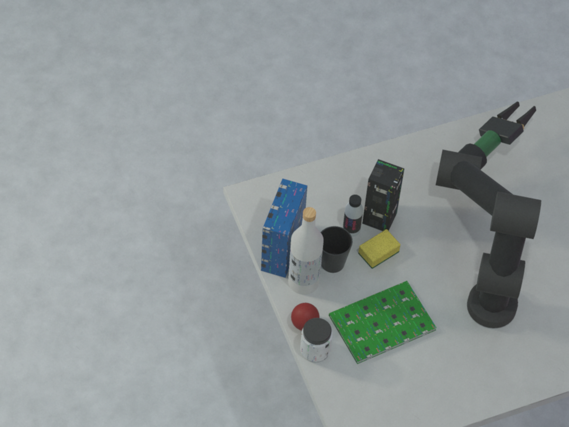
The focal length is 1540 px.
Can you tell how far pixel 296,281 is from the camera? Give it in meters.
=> 3.71
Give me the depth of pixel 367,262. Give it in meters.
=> 3.8
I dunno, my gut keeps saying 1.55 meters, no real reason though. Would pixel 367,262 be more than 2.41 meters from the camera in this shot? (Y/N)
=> Y.
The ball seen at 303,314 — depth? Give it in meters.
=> 3.64
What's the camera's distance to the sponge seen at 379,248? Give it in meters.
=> 3.78
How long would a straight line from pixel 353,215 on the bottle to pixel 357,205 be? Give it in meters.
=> 0.03
